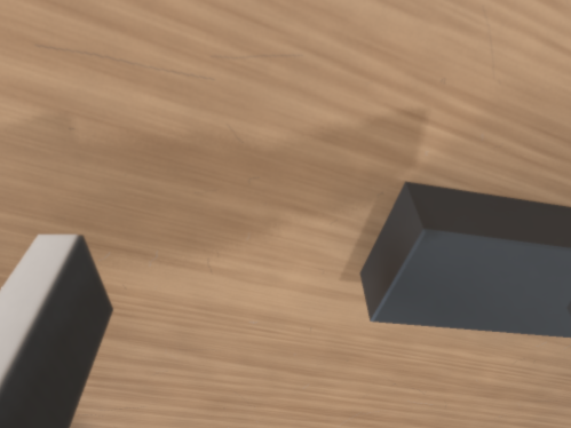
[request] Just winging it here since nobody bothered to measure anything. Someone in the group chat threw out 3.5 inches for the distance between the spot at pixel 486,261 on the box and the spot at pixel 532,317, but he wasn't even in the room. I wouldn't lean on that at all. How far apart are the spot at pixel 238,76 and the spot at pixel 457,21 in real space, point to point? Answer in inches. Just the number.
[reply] 2.4
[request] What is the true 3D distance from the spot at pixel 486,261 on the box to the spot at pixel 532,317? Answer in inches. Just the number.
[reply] 1.7
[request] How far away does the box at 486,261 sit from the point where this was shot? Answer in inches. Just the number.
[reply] 5.7
